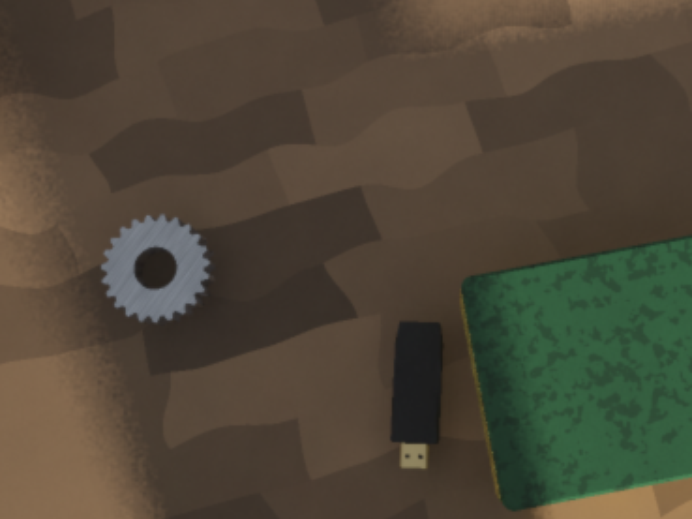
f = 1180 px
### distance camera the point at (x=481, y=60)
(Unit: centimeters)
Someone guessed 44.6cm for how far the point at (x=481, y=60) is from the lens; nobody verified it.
35.4

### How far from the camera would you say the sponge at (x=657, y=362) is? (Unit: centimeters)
30.5

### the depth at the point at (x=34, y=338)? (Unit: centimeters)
35.3

